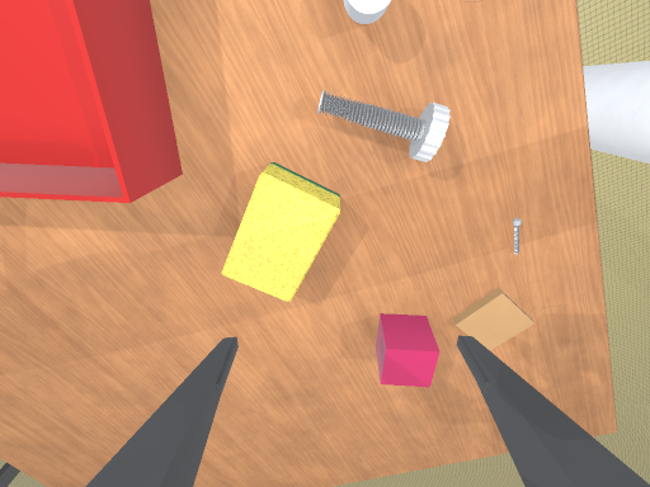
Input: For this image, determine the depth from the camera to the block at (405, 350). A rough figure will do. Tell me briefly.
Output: 0.27 m or so.
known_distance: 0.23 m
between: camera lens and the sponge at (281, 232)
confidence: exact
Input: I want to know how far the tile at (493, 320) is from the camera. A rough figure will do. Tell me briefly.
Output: Depth: 0.29 m.
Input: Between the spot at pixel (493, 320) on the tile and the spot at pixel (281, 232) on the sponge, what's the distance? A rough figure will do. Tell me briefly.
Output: Straight line: 0.22 m.
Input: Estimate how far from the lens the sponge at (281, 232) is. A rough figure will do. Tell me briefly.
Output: It's 0.23 m.
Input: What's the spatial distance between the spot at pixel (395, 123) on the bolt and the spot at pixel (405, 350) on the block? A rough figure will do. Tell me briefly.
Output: 0.19 m
